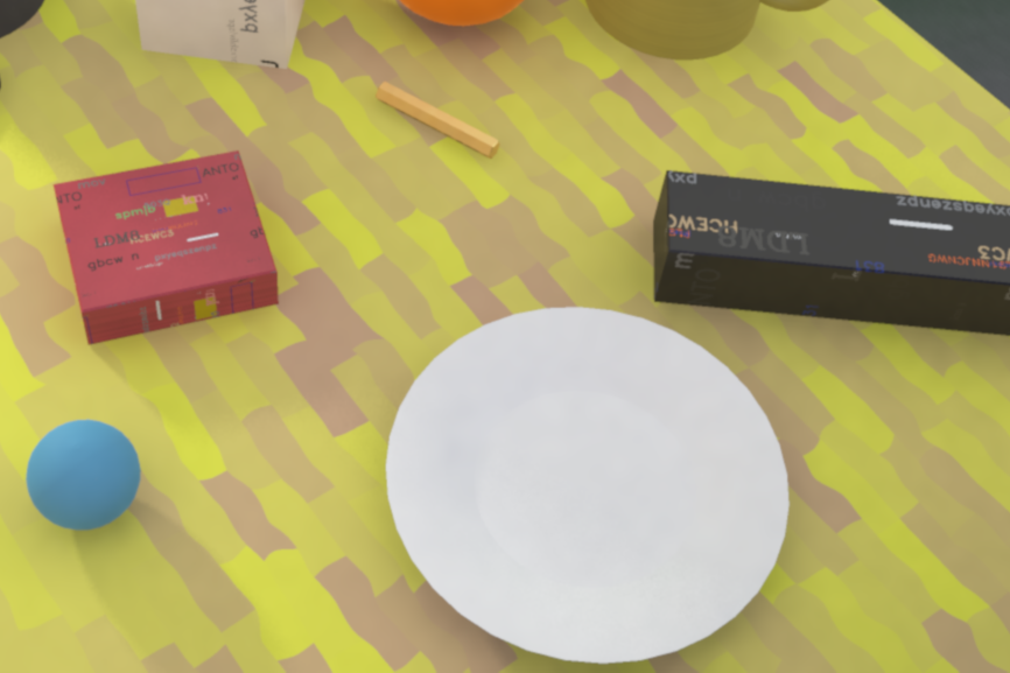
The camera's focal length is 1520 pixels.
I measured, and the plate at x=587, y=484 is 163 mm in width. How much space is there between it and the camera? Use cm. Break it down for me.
Actual span ≈ 16.3 cm, as given
Endpoints: (394, 421), (779, 549)
Span in the image = sqrt((779 - 394)^2 + (549 - 421)^2) = 406 px
Distance from the camera = focal length * actual span / span in the image = 1520 * 16.3 / 406 = 61.0 cm
